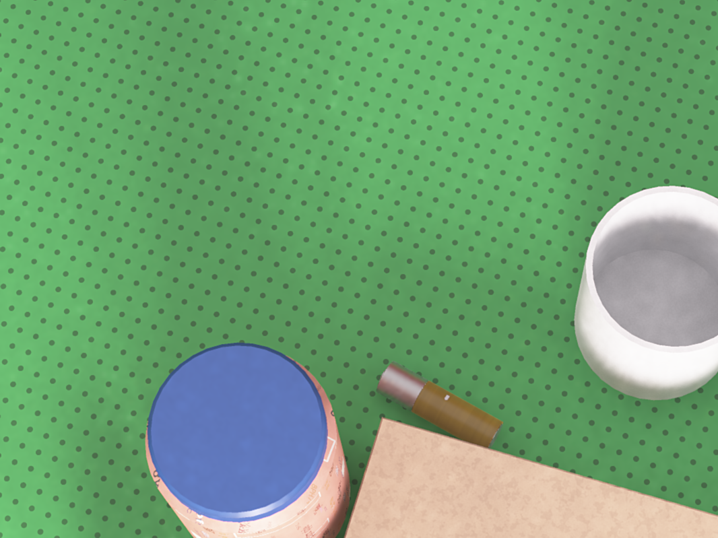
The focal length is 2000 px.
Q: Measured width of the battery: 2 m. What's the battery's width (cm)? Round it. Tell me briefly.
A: It looks closer to 2 centimeters, so I'd double-check that 2 m.
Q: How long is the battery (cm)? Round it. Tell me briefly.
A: 7 centimeters, roughly.
